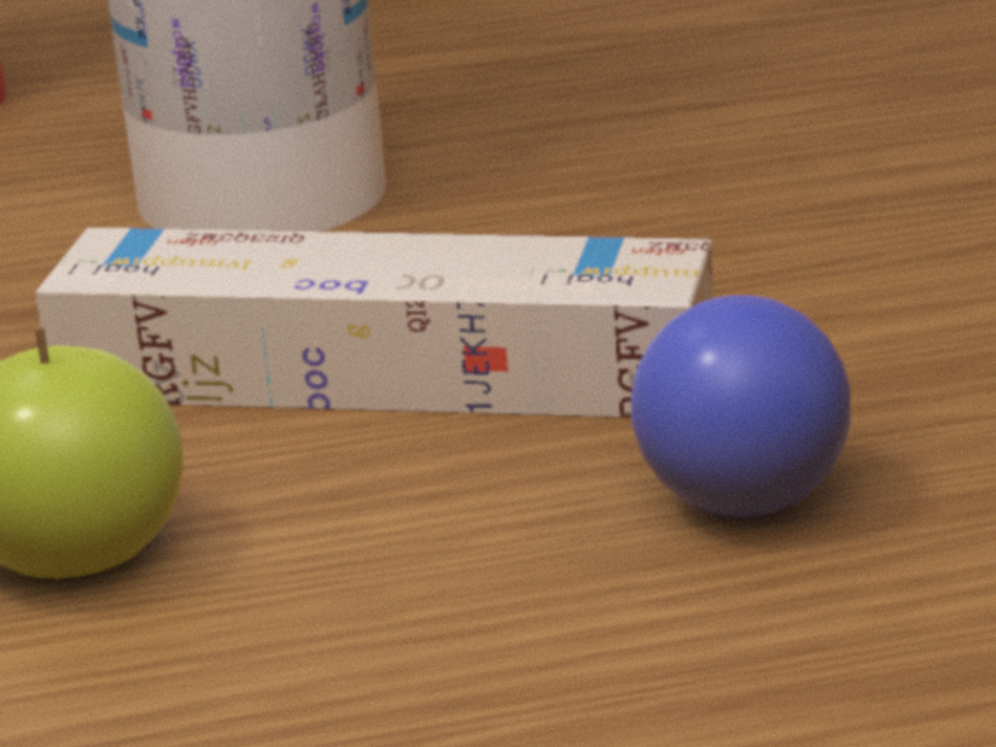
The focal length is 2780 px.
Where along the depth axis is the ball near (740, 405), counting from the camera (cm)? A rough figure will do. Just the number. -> 73
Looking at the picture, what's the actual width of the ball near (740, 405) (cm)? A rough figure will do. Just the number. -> 6
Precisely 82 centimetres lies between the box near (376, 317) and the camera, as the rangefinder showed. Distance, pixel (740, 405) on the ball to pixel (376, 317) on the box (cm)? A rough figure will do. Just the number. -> 14
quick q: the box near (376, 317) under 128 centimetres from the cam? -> yep
